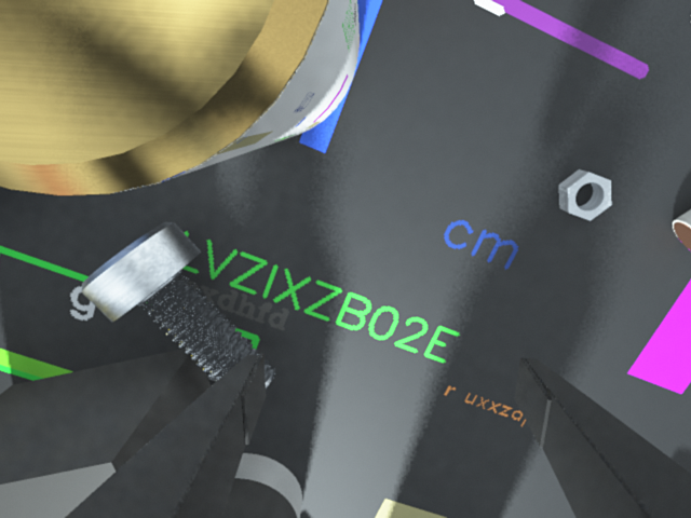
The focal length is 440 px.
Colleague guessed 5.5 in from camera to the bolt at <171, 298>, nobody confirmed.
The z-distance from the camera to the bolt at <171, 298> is 6.4 in.
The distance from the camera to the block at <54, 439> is 6 in.
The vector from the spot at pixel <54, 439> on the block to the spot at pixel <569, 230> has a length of 7.8 in.
